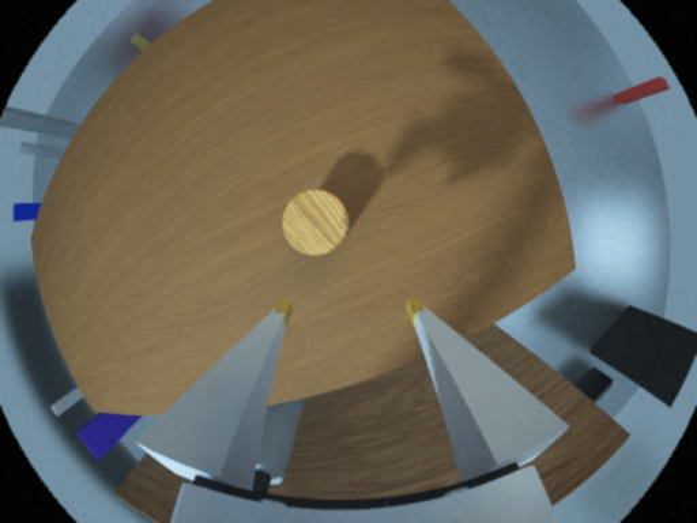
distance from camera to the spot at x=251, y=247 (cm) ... 26.7
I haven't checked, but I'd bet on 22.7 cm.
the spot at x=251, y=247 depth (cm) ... 26.7
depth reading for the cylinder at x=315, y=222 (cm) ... 18.6
